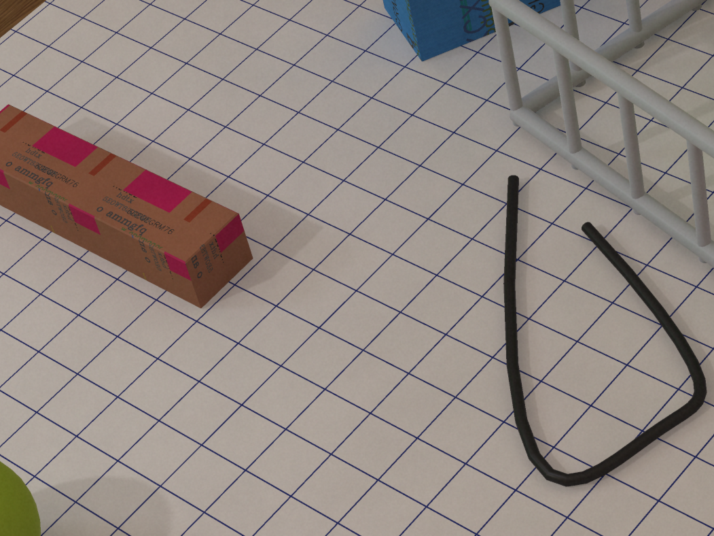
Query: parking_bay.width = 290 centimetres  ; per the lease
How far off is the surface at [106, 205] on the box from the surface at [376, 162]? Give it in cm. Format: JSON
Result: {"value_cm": 15.9}
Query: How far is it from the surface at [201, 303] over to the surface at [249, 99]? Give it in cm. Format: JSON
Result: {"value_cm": 17.3}
